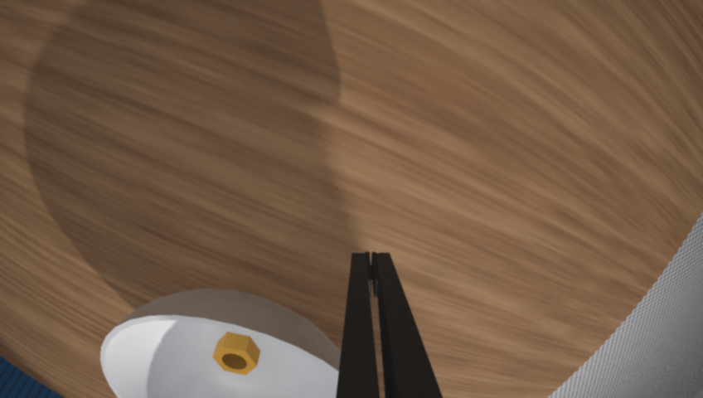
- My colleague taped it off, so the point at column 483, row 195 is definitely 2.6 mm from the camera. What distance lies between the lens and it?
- That 2.6 mm doesn't fit this picture. I'd estimate 174 mm.
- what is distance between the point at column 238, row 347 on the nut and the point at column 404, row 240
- 119 mm.
